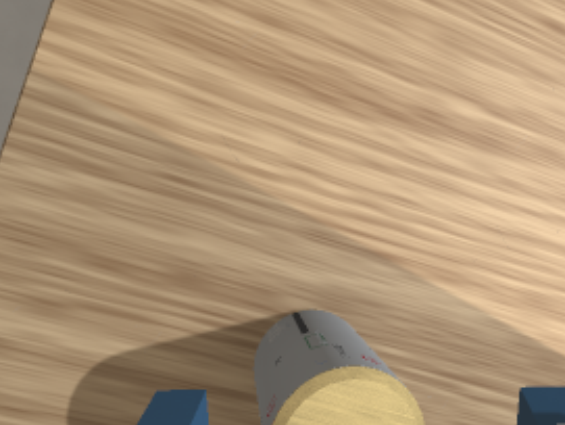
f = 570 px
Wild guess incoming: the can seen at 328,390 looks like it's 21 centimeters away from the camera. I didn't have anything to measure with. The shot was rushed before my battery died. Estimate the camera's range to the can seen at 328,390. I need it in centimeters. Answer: It's roughly 23 centimeters from the lens.
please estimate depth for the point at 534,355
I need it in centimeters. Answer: It's roughly 36 centimeters from the lens.
